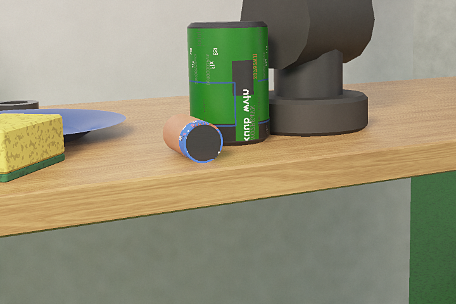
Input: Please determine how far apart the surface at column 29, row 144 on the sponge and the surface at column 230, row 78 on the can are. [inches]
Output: 7 inches
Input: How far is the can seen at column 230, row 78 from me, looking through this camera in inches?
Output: 26 inches
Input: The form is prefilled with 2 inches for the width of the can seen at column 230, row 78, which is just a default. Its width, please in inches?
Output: 3 inches
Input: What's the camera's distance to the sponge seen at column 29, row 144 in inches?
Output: 23 inches
